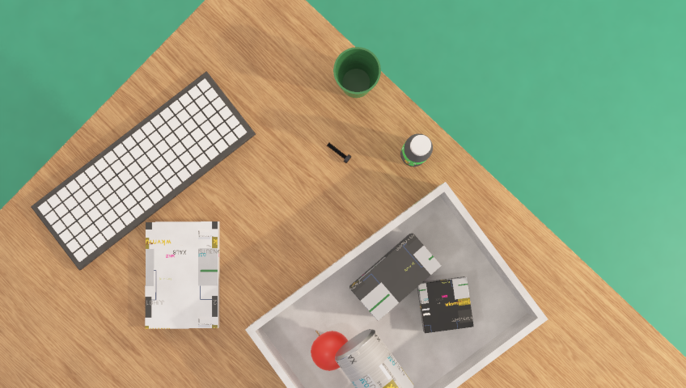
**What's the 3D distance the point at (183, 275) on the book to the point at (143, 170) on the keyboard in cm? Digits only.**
18

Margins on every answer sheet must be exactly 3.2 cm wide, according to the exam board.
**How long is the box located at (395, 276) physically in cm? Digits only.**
13

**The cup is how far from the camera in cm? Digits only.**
130

